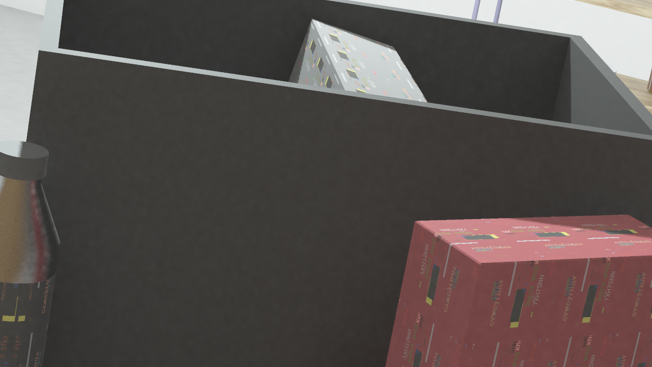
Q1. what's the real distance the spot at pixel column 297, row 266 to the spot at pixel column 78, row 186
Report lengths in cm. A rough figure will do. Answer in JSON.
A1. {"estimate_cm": 14}

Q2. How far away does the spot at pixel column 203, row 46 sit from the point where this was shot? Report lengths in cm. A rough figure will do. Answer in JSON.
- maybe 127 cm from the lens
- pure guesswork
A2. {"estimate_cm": 137}

